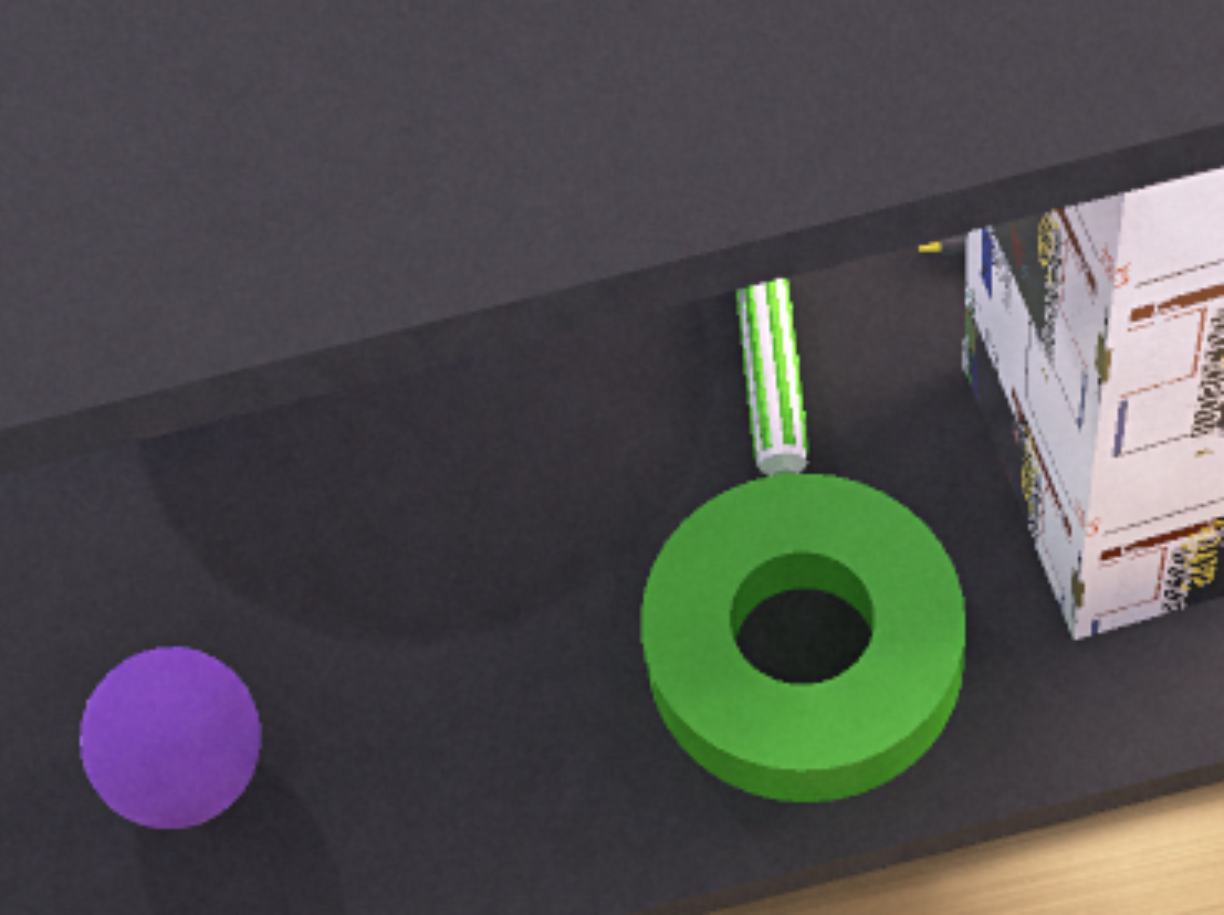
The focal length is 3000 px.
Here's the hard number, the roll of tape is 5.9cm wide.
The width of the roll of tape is 5.9cm.
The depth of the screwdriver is 59.5cm.
